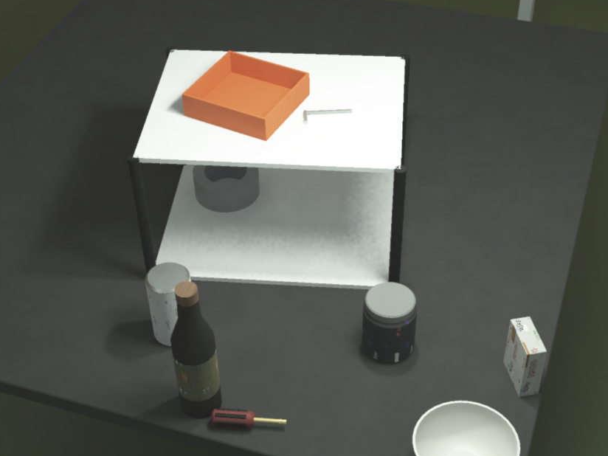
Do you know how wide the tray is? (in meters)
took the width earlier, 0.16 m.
0.16 m.
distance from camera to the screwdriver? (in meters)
1.42 m.
